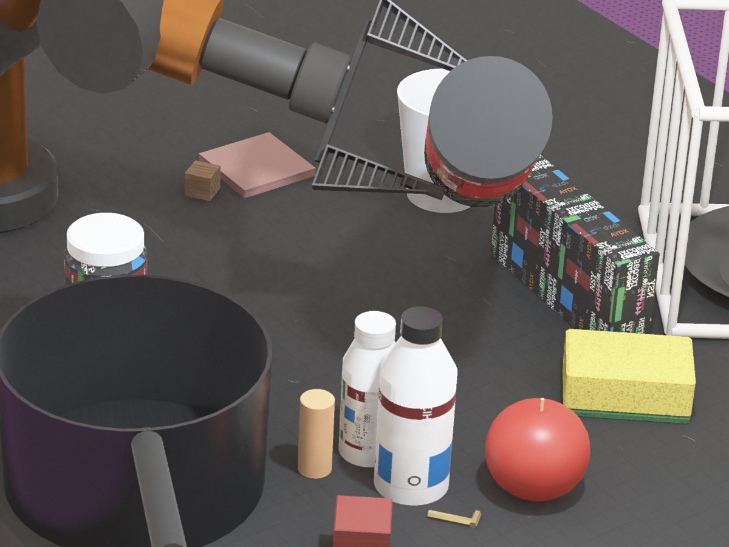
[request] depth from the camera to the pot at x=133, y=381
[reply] It's about 1.99 m away.
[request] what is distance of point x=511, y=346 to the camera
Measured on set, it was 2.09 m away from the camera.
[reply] It's 2.09 m away.
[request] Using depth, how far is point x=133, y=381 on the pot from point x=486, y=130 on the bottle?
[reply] Straight line: 0.36 m.
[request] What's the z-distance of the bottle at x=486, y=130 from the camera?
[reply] 1.84 m.
